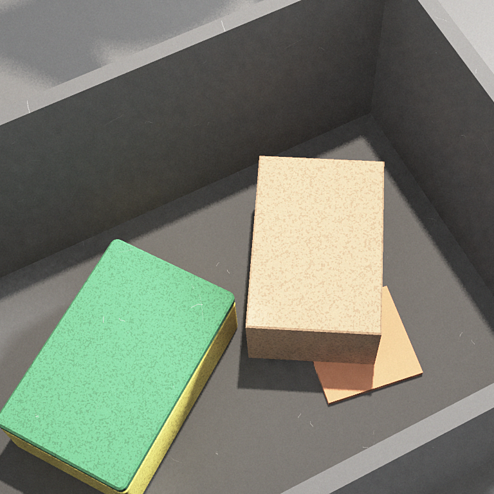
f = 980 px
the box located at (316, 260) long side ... 97 mm
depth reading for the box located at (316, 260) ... 451 mm
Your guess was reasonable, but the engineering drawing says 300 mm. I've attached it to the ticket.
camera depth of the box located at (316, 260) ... 300 mm
